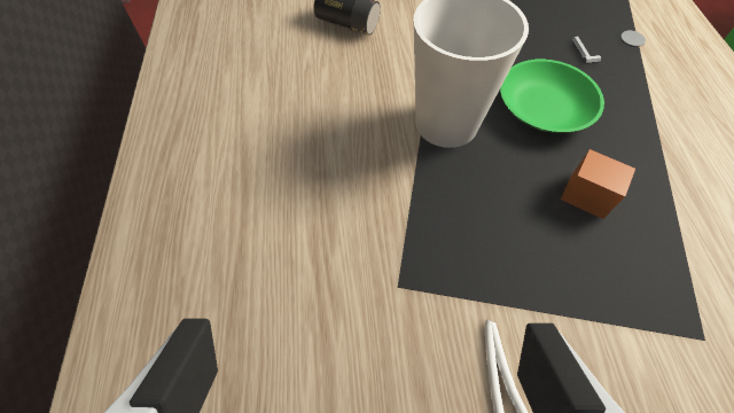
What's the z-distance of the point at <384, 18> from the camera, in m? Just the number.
0.462

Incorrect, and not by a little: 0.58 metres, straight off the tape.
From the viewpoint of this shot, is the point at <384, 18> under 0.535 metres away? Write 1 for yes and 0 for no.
0

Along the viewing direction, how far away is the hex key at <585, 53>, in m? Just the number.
0.532

